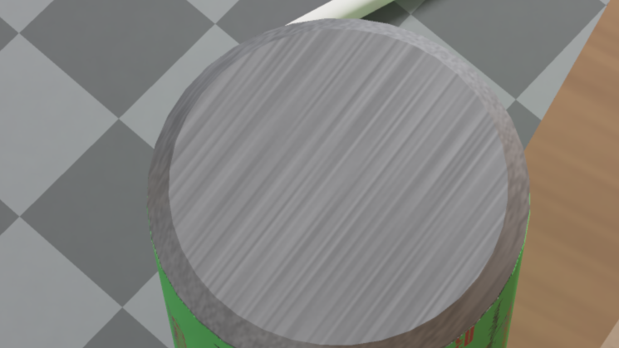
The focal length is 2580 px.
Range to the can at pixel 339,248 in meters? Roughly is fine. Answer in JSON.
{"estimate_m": 0.44}
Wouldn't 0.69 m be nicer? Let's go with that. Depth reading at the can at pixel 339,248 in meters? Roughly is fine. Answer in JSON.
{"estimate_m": 0.44}
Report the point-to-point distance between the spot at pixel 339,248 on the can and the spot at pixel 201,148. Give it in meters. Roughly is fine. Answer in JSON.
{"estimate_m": 0.03}
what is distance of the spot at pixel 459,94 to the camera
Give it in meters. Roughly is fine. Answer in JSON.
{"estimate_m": 0.45}
